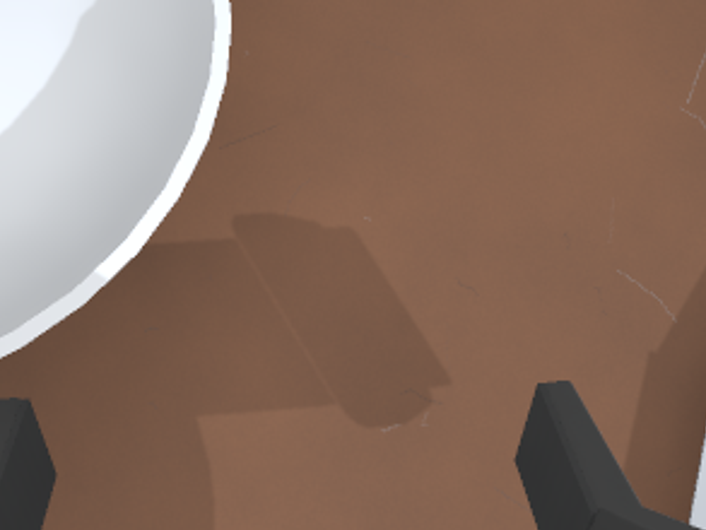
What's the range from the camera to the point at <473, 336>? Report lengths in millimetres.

Roughly 146 mm from the viewpoint.

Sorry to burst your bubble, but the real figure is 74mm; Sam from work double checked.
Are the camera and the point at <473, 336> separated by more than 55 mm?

yes

